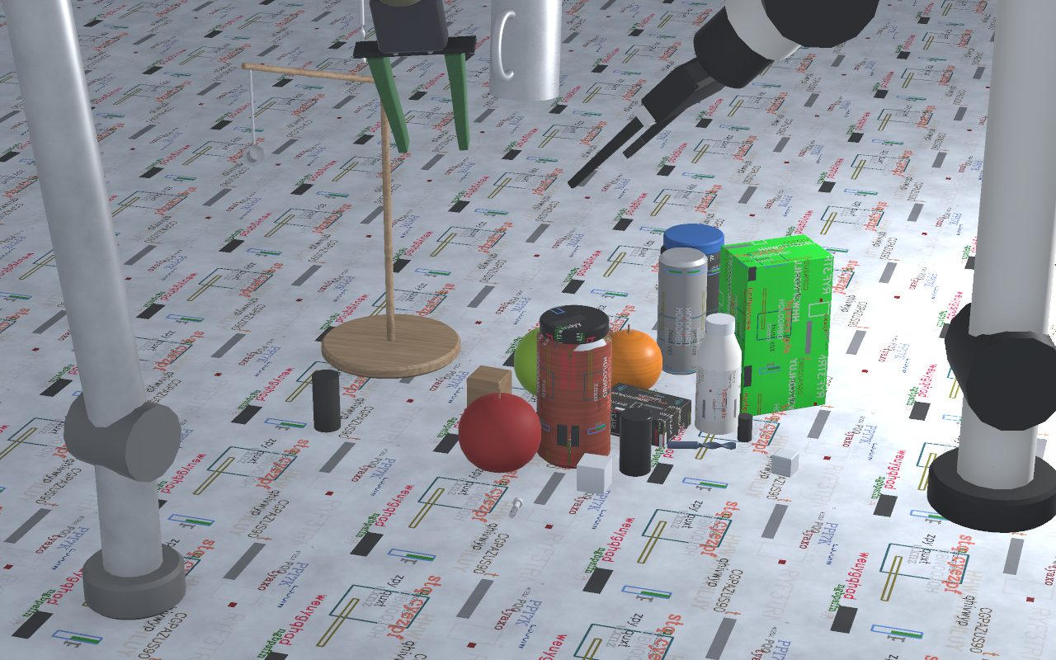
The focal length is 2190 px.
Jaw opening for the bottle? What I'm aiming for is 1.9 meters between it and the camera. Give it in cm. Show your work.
Distance ≈ 226.5 cm
Opposite edges: (696, 373), (740, 374)
Span in pixels = sqrt((740 - 696)^2 + (374 - 373)^2) = 44 px
Actual span = distance * span in pixels / focal length = 226.5 * 44 / 2190 = 4.6 cm
